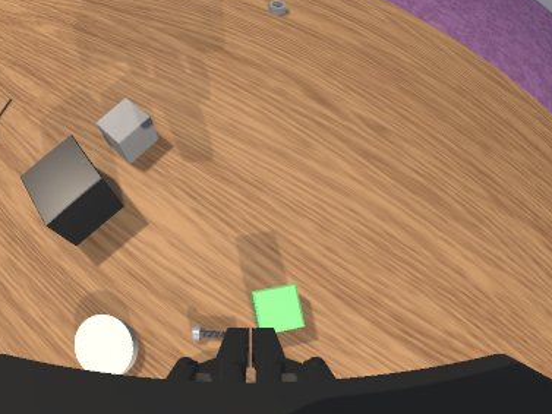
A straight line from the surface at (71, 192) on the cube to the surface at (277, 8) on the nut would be 30.8 centimeters long.
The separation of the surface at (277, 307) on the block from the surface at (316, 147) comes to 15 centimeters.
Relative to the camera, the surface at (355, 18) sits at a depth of 38.3 centimeters.
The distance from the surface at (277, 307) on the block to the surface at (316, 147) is 15 centimeters.
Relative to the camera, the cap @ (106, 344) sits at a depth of 20.3 centimeters.
